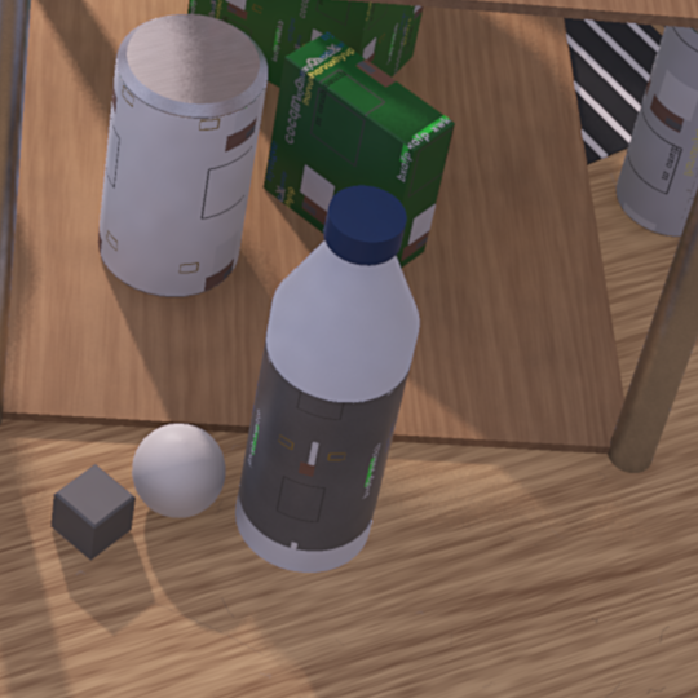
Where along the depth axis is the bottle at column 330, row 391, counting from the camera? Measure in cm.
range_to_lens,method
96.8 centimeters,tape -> I'll go with the given 96.8 centimetres.
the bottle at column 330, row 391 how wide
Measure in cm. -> 5.7 centimetres wide.
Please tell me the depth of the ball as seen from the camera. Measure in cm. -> That's 103.5 centimetres.
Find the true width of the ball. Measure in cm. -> 3.9 centimetres wide.
